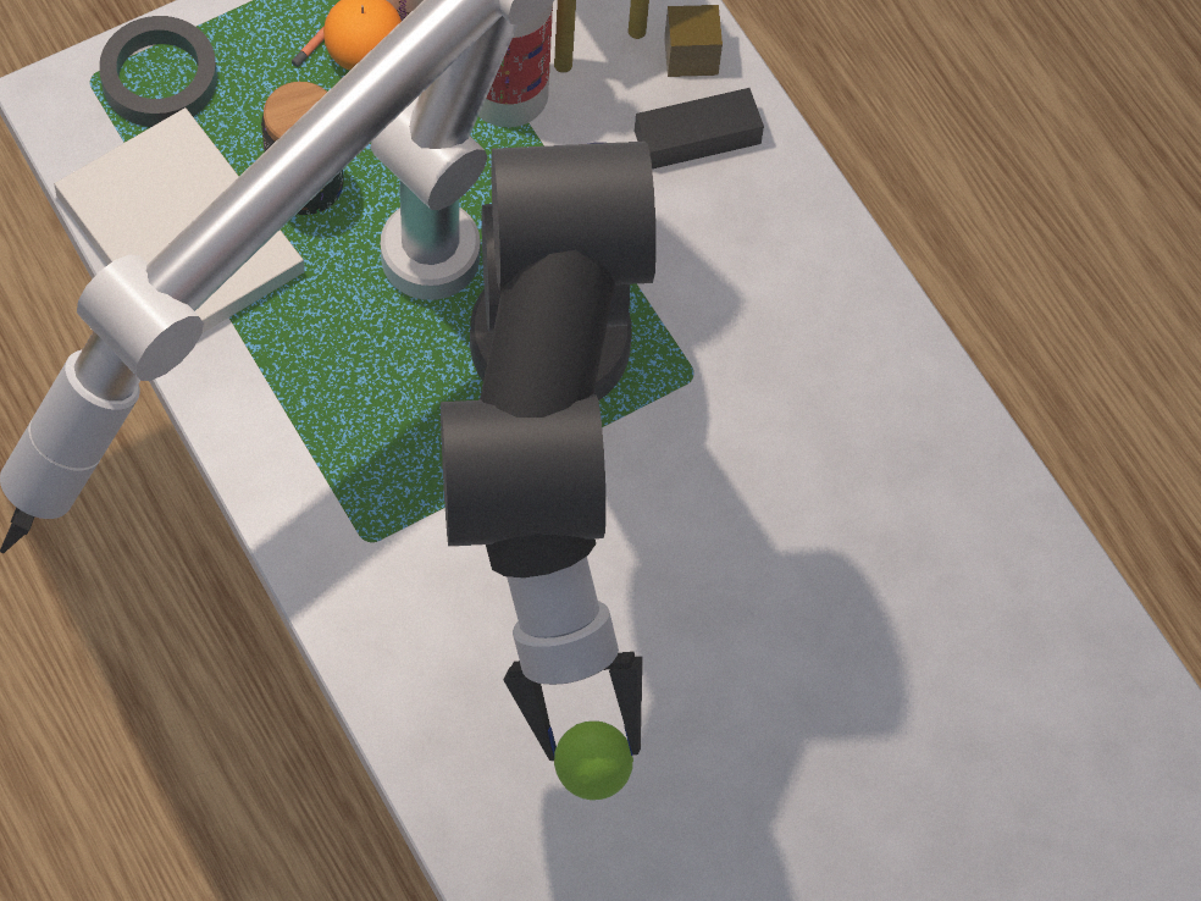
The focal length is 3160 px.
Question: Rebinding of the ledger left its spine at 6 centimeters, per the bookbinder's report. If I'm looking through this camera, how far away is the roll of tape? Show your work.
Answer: Physical size ~ 10.7 cm
Opposite edges: (101, 83), (214, 56)
Size in pixels = sqrt((214 - 101)**2 + (83 - 56)**2) = 116 px
Distance from the camera = focal length * physical size / size in pixels = 3160 * 10.7 / 116 = 291.5 cm
